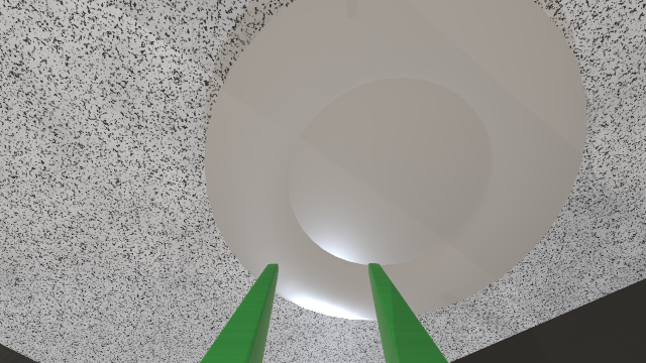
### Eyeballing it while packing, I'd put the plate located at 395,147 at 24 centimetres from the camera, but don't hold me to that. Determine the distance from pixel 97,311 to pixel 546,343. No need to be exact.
That's roughly 221 centimetres.

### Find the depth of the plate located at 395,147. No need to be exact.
Looks like 19 centimetres.

